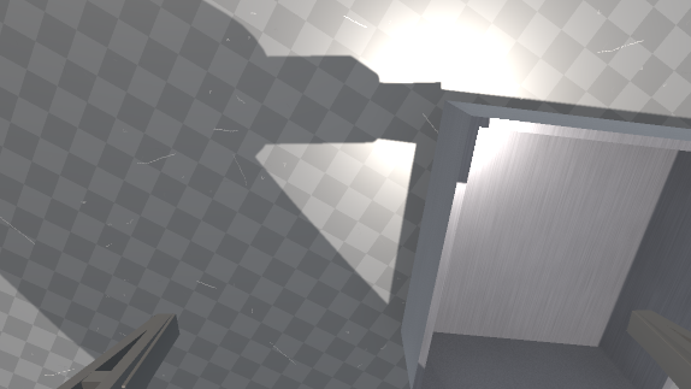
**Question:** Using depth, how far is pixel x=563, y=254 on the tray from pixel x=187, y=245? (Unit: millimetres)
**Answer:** Looks like 218 mm.

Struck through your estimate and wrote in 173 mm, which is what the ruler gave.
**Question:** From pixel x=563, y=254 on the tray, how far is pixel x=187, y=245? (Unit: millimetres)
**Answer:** You said it's 173 mm.

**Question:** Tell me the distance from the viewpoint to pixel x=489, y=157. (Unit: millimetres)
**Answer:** The camera is 162 mm from pixel x=489, y=157.

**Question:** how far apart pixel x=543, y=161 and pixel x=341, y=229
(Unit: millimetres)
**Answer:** I get 91 mm.

